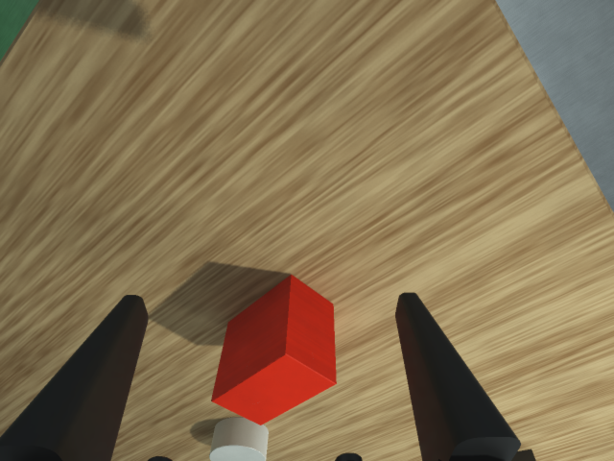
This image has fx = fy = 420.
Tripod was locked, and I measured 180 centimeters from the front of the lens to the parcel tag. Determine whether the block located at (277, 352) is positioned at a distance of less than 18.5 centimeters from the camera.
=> no
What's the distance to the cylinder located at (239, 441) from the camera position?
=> 40.8 centimeters
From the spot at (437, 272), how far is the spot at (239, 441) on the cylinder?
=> 25.9 centimeters
